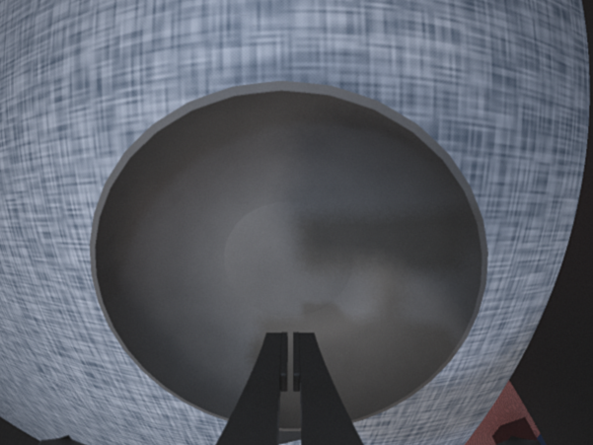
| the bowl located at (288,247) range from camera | 15 cm |
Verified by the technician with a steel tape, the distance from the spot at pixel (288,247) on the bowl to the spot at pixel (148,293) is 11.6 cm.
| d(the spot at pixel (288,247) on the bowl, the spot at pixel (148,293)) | 11.6 cm |
